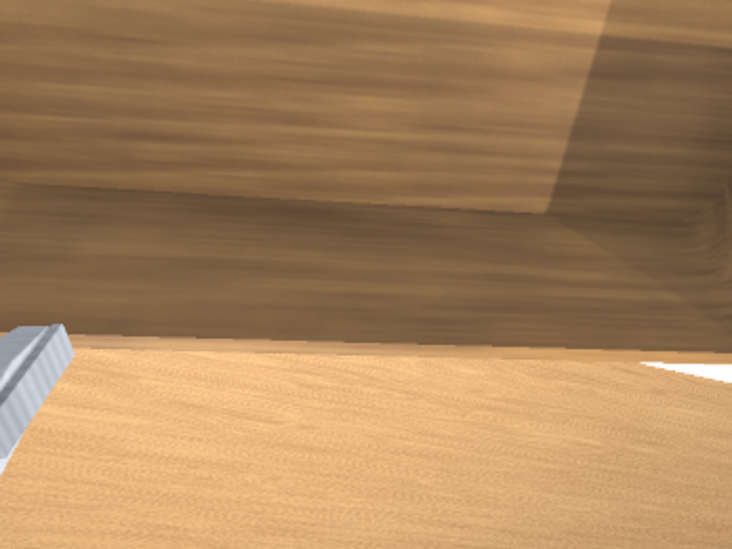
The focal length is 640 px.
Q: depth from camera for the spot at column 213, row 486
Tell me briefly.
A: Looks like 1666 mm.
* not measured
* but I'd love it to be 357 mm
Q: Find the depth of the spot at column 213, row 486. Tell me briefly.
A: It's about 1666 mm away.
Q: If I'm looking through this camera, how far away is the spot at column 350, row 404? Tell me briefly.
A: Its depth is about 1444 mm.
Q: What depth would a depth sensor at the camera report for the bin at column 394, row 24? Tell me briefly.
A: Roughly 216 mm.
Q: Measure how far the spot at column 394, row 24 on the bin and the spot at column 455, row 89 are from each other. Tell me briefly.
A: Approximately 34 mm.
